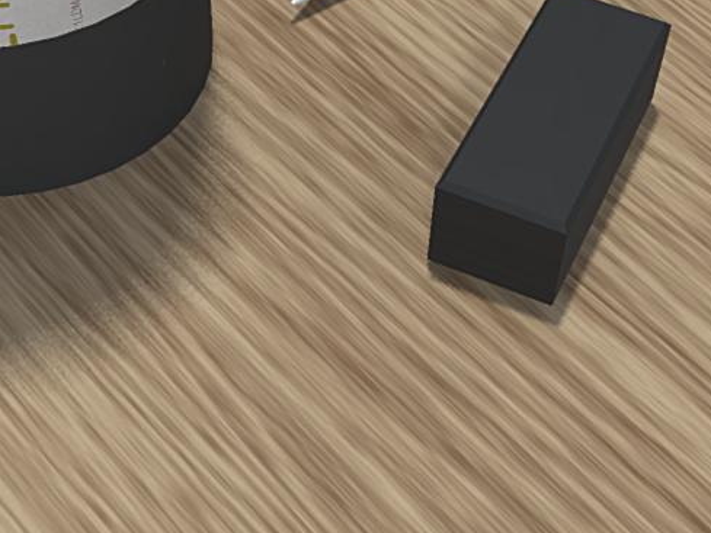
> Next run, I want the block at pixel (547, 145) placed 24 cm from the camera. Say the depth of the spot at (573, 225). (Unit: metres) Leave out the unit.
0.278
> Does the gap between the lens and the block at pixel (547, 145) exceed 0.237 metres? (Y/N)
Y
